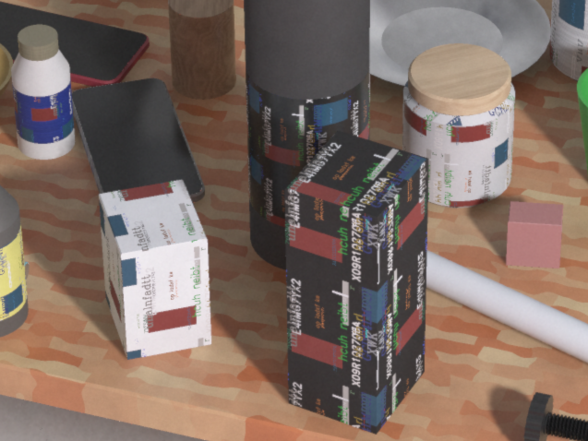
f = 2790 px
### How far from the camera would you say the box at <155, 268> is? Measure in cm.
Approximately 192 centimetres.

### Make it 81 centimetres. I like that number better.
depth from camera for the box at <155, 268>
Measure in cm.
Approximately 192 centimetres.

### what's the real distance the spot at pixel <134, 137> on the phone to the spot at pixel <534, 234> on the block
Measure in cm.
Approximately 34 centimetres.

